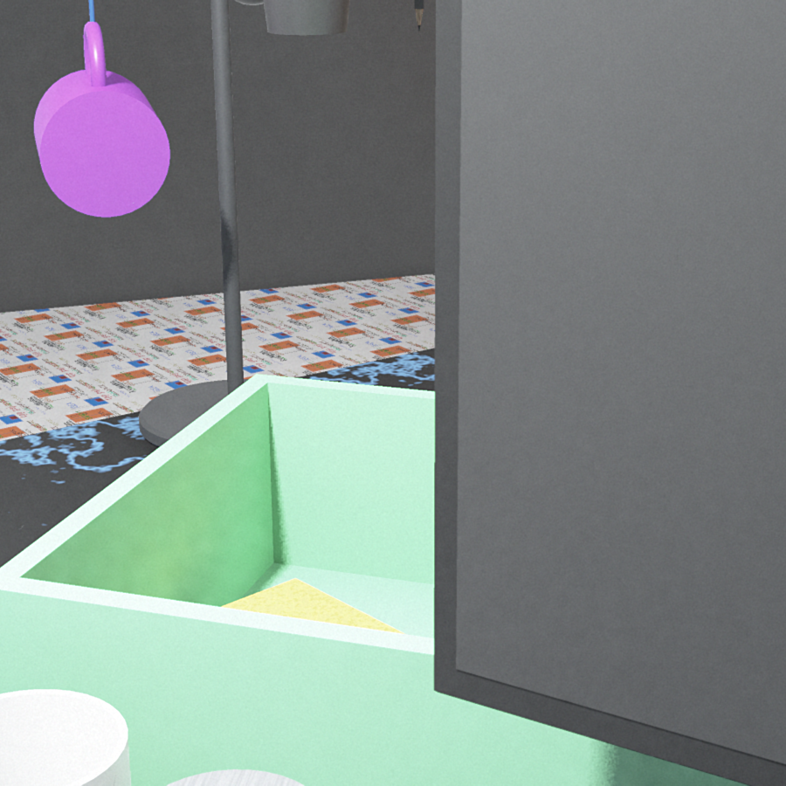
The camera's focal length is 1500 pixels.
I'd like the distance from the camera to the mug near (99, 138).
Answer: 96.3 cm
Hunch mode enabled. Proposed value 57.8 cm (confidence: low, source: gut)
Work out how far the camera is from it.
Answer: 96.3 cm
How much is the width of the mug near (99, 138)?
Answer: 7.9 cm
